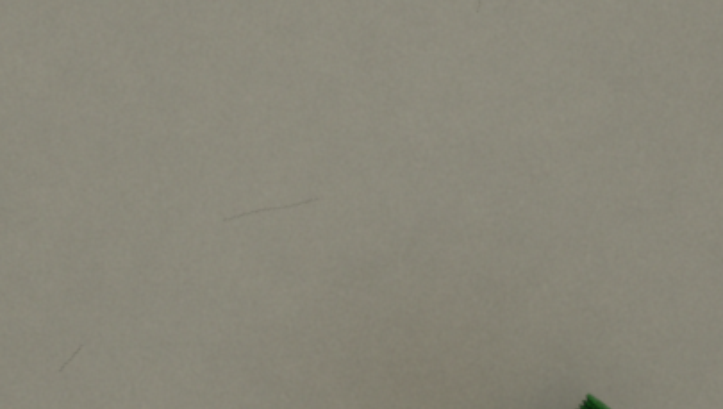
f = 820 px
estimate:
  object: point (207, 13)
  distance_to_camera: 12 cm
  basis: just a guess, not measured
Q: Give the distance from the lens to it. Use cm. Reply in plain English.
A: Looks like 19 centimeters.
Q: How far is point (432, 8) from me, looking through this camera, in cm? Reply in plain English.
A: That's 18.5 centimeters.
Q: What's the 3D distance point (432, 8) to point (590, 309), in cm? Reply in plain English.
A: My estimate is 7.6 centimeters.
